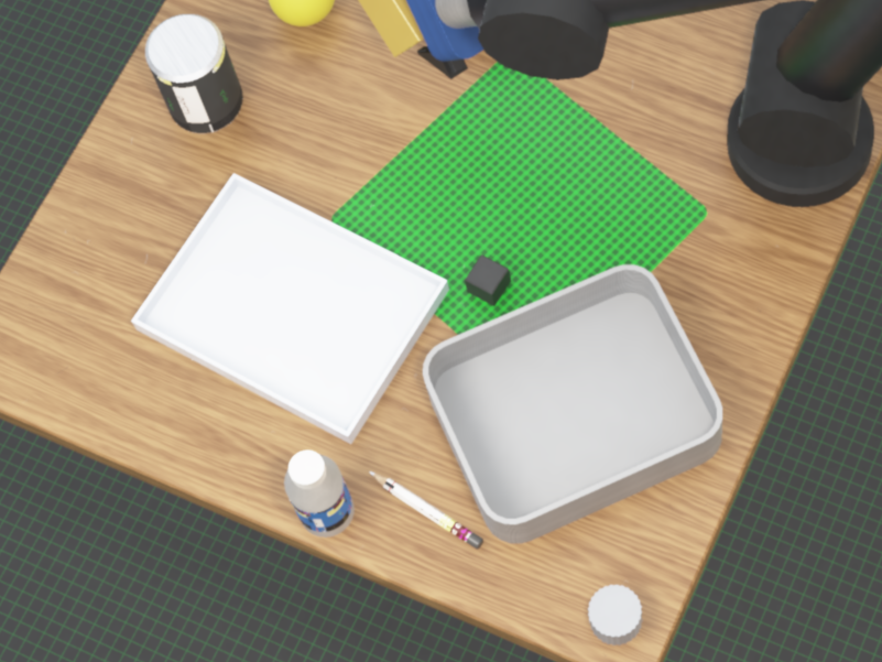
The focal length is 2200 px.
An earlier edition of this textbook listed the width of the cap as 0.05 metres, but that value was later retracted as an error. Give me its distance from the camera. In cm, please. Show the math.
True size ~ 4.5 cm
Edge pixels: (588, 615), (641, 615)
Size in pixels = 641 - 588 = 53 px
Depth = focal length * true size / size in pixels = 2200 * 4.5 / 53 = 186.8 cm
